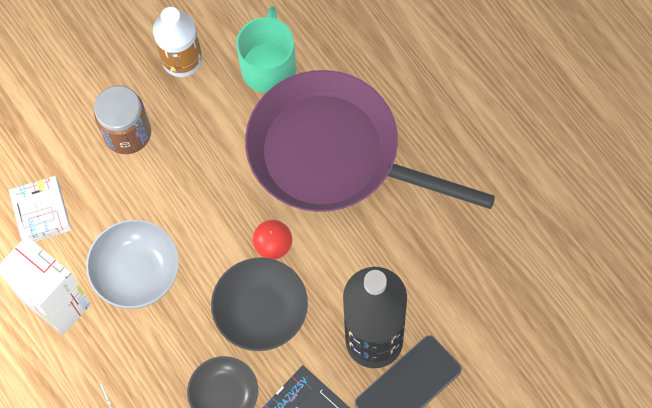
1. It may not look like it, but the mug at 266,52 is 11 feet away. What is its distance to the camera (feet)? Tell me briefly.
Along the camera's viewing axis, the mug at 266,52 is 11 feet out.
